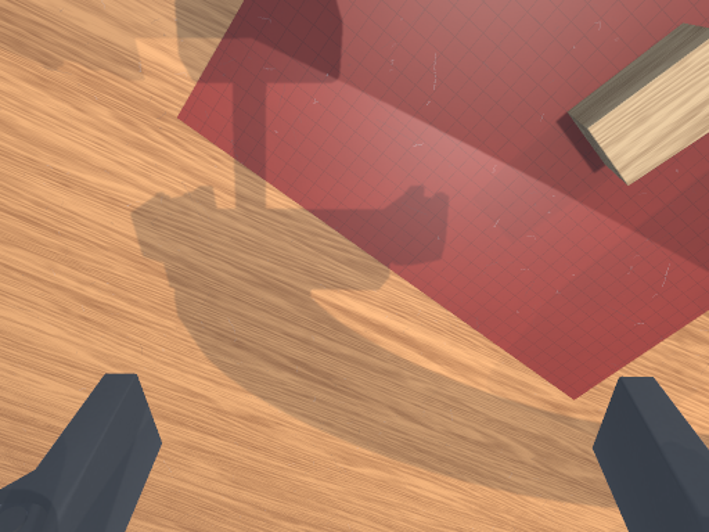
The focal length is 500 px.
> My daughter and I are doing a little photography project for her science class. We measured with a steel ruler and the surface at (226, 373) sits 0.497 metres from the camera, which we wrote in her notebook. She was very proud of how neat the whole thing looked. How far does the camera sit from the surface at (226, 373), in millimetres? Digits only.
497
